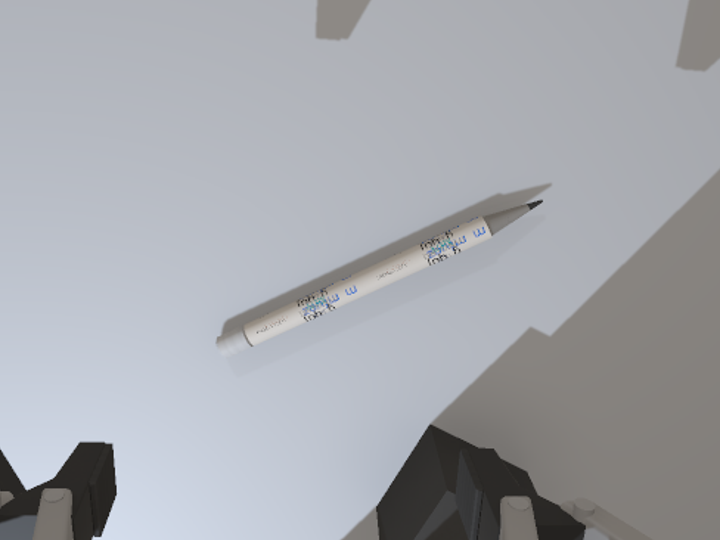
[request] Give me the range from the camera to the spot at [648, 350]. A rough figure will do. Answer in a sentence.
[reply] The depth at the spot at [648, 350] is 29cm.
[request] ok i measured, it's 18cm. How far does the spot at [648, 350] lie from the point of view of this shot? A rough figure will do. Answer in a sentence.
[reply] The camera sees the spot at [648, 350] at a depth of 18cm.
